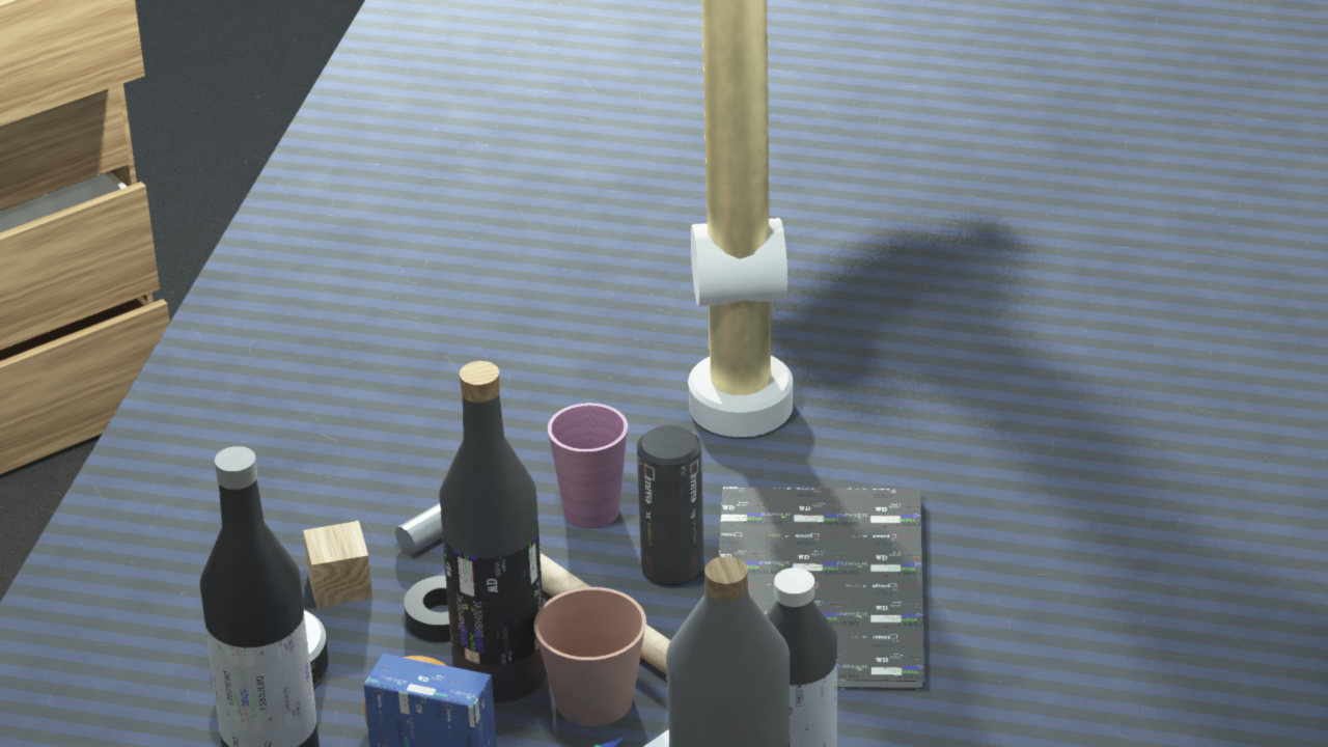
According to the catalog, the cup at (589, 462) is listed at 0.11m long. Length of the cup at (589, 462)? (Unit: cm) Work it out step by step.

Physical size ≈ 11.0 cm (given)
Answer: 11.0 cm
